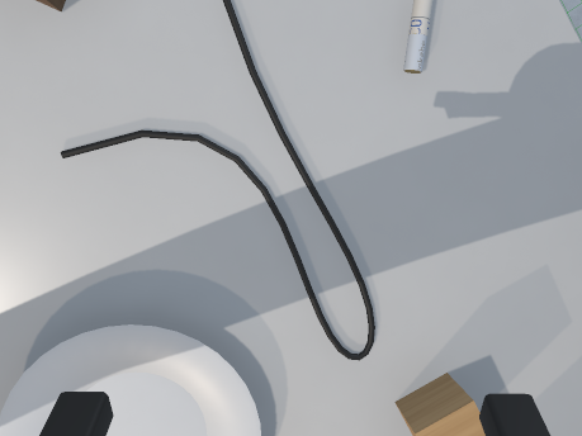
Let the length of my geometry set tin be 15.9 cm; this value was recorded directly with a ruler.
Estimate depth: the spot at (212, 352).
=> Maybe 29.3 cm.
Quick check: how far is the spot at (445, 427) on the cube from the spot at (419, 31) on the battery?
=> Around 22.2 cm.
